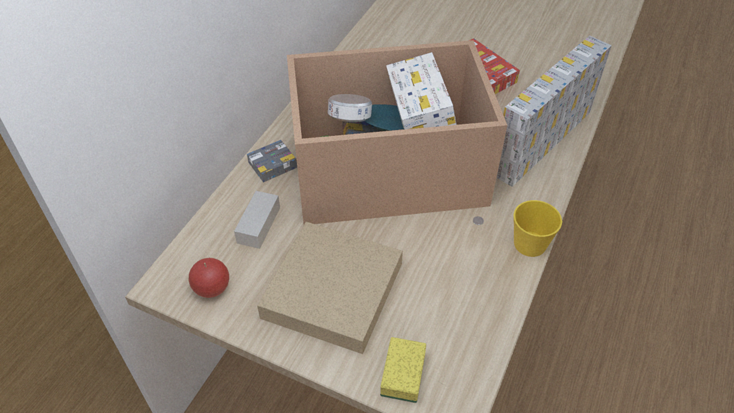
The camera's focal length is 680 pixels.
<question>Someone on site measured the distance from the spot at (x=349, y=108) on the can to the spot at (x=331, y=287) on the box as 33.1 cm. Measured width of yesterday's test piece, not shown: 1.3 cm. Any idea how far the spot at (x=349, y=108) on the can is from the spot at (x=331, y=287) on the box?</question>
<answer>I'll go with the given 33.1 cm.</answer>
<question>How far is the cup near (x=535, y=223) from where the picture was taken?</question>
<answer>It's 128.2 cm away.</answer>
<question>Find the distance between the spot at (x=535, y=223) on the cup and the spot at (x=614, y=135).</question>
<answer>It comes to 131.1 cm.</answer>
